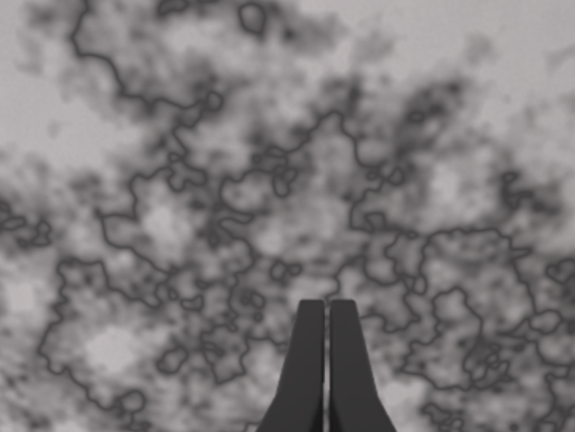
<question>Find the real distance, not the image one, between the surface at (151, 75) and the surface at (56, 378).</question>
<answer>Taking depth into account, the surface at (151, 75) and the surface at (56, 378) are 2.9 inches apart.</answer>
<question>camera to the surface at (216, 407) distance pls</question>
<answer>The surface at (216, 407) is at a depth of 6.2 inches.</answer>
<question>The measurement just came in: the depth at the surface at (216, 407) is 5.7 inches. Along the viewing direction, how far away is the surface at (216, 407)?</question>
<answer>The camera sees the surface at (216, 407) at a depth of 5.7 inches.</answer>
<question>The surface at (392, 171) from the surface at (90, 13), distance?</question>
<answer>The direct distance between the surface at (392, 171) and the surface at (90, 13) works out to 2.3 inches.</answer>
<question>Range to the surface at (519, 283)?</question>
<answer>The distance between the lens and the surface at (519, 283) is 5.1 inches.</answer>
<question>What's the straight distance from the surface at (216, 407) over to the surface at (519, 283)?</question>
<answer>Going straight from the surface at (216, 407) to the surface at (519, 283) covers 2.7 inches.</answer>
